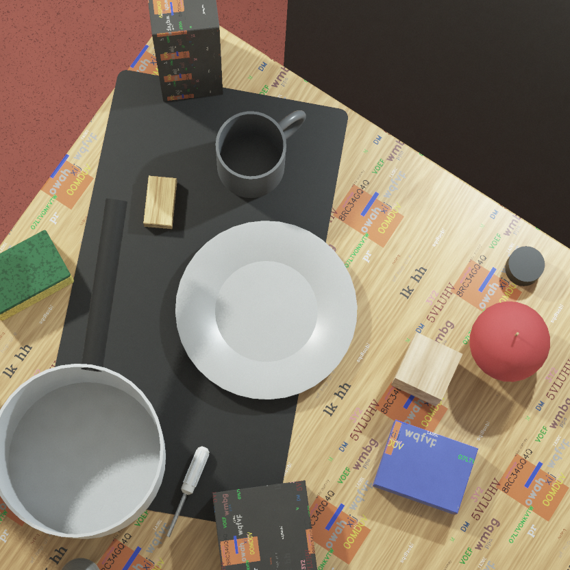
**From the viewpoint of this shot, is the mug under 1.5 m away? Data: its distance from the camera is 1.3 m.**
Yes.

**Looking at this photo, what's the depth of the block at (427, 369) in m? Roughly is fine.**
1.2

